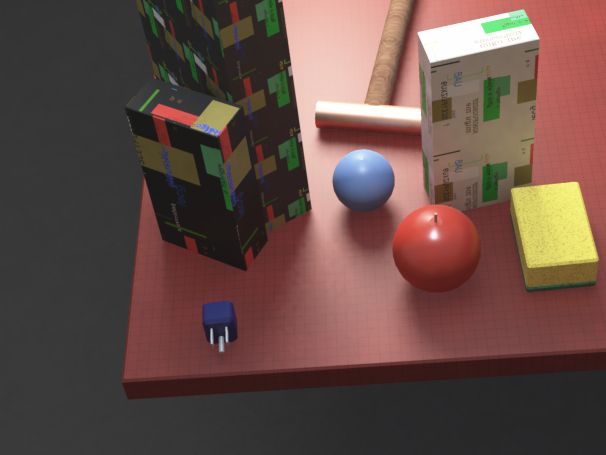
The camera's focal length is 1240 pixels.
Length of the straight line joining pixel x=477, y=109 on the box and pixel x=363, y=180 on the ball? 125 mm.
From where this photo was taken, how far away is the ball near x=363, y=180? 1102 mm.
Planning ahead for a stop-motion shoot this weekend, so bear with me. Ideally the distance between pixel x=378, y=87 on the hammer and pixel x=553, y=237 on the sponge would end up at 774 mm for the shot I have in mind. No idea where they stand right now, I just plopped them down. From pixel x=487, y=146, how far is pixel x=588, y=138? 150 mm.
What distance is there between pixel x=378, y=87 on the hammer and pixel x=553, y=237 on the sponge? 256 mm.
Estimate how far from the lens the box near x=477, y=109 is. 1040 mm.
